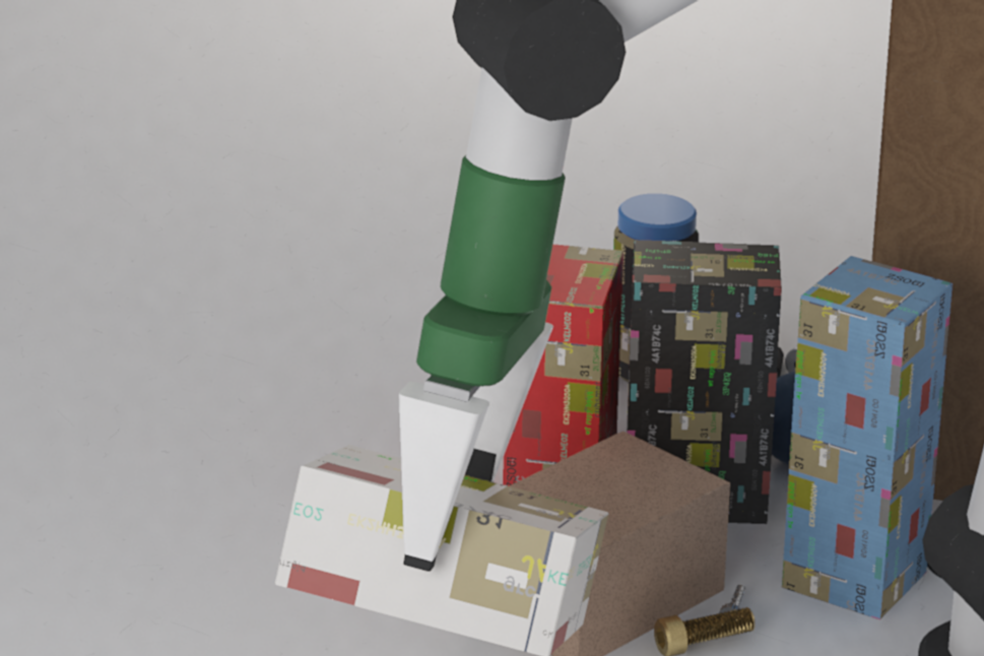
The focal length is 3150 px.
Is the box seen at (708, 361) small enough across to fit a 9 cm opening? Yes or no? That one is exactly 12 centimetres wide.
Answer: no
